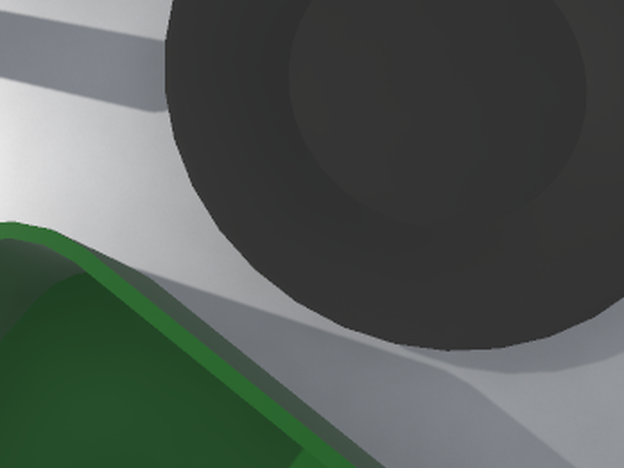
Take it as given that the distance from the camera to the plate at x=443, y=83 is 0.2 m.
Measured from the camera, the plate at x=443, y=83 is 0.2 m away.
